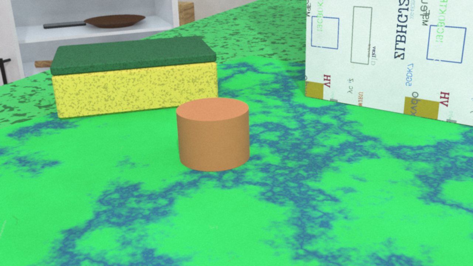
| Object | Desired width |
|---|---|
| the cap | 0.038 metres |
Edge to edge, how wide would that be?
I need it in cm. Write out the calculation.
Depth ≈ 26.7 cm
Edges: (178, 137), (249, 132)
Apparent size = √((249 − 178)² + (137 − 132)²) = 71 px
Focal length ≈ 510 px
Physical size = depth × apparent size ÷ focal length = 26.7 × 71 ÷ 510 = 3.7 cm
